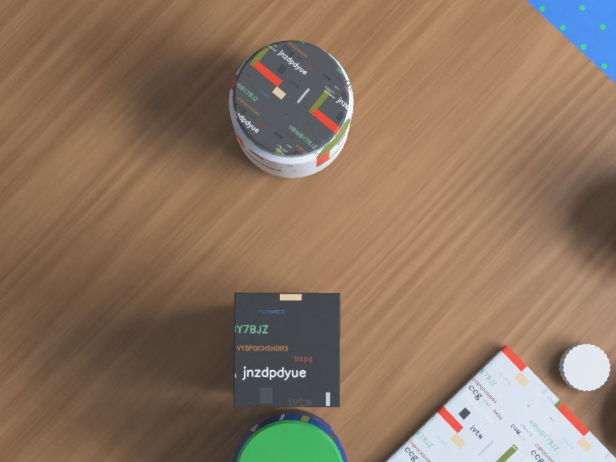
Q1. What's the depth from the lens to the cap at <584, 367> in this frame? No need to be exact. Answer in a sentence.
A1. The camera is 102 centimeters from the cap at <584, 367>.

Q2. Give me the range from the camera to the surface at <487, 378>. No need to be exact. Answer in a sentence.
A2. I'd say 102 centimeters.

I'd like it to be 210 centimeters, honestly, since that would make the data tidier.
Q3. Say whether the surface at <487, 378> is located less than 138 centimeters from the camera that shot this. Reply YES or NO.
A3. YES

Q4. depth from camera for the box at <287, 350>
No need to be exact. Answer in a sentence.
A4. That's 84 centimeters.

